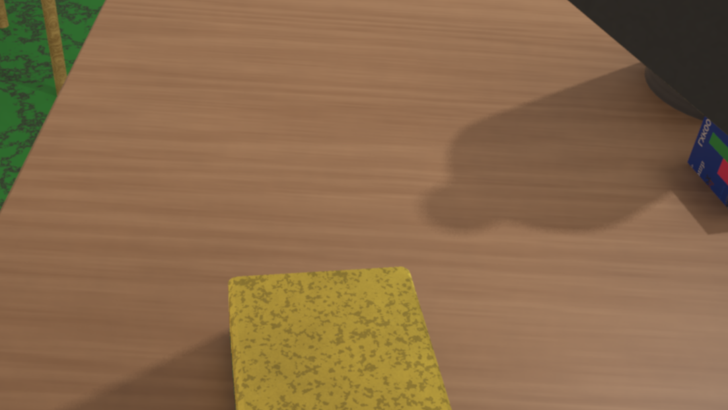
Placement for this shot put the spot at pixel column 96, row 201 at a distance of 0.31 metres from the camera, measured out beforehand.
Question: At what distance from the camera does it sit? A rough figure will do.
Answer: 0.31 metres.

